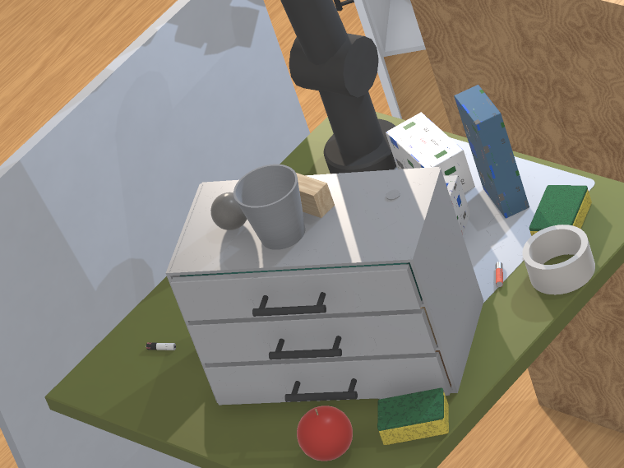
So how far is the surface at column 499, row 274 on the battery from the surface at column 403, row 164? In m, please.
around 0.31 m
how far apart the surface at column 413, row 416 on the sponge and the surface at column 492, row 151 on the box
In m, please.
around 0.46 m
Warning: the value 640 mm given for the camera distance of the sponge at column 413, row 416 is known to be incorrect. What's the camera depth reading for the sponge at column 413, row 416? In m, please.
around 4.83 m
